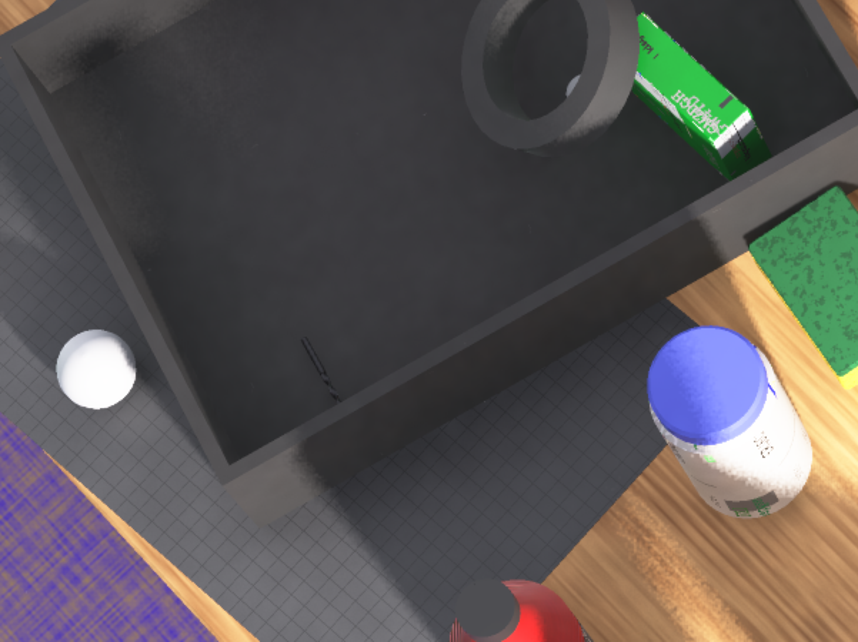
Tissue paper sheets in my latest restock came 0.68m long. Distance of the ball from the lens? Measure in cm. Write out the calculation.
True span: about 4.1 cm
Endpoints: (68, 396), (123, 342)
Span in pixels = sqrt((123 - 68)^2 + (396 - 342)^2) = 77 px
Focal length: about 5390 px
Distance = focal length * true span / span in pixels = 5390 * 4.1 / 77 = 287.0 cm
